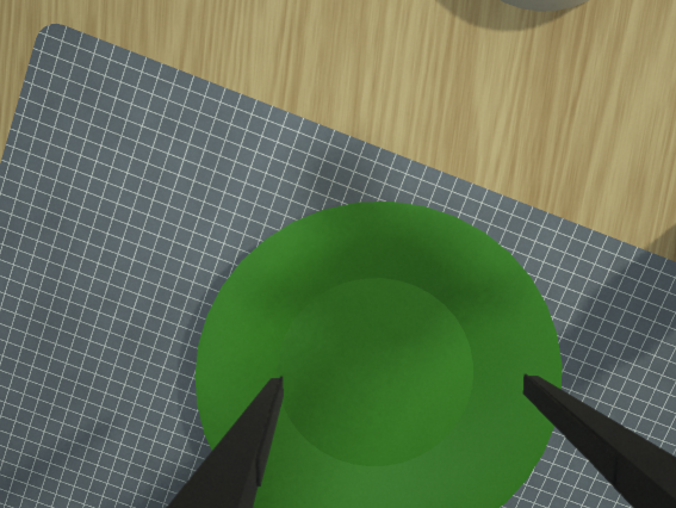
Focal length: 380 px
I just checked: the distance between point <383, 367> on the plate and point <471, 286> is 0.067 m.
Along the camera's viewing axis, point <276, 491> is 0.218 m out.
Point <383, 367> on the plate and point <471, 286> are 0.067 m apart.
